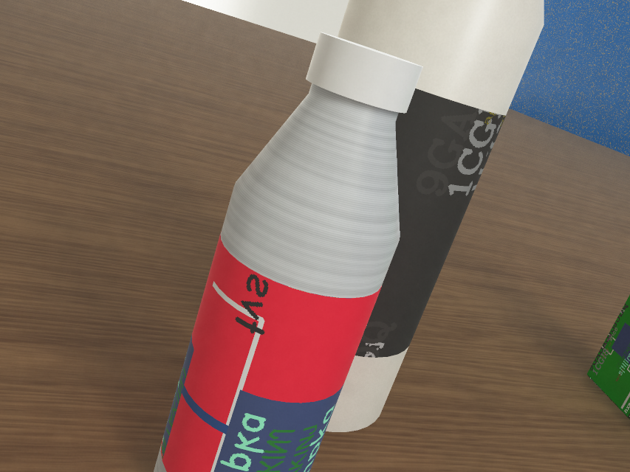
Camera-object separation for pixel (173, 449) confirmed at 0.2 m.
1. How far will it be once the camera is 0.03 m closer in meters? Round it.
0.17 m
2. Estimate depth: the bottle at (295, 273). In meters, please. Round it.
~0.17 m
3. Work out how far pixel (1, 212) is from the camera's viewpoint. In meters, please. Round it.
~0.38 m
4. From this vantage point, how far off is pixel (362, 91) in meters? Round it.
~0.16 m
